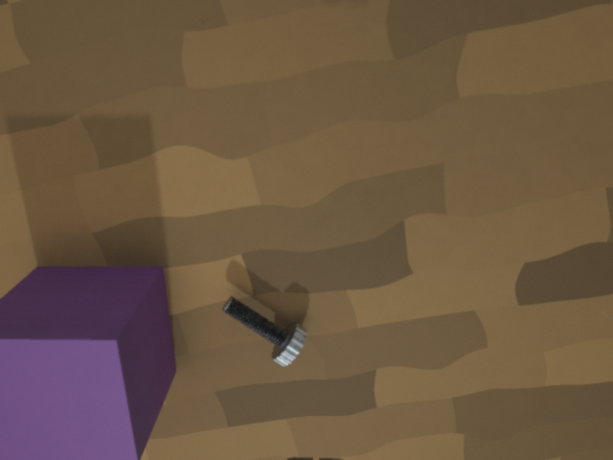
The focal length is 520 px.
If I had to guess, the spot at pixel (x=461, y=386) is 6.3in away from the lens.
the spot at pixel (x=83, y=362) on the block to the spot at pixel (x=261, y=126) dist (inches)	3.2
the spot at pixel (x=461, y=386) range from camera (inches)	7.3
